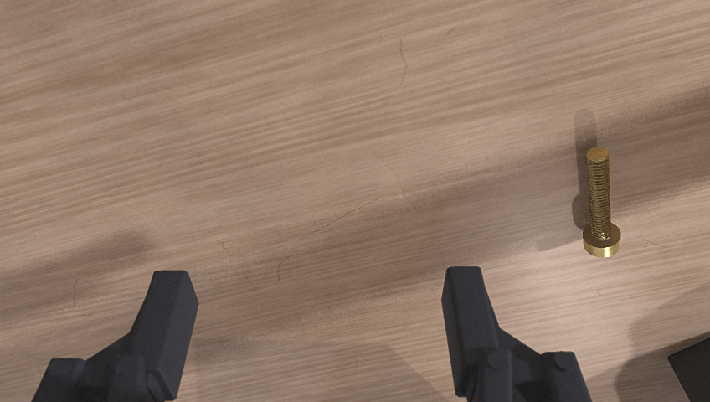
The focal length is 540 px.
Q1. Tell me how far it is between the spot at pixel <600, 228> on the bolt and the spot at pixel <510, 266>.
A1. 4.7 cm

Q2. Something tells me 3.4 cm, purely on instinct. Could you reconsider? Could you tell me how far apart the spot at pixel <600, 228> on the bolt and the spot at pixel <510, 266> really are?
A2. 4.7 cm

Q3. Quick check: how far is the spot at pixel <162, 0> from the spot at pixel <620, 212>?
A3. 20.1 cm

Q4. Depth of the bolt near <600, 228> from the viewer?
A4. 22.9 cm

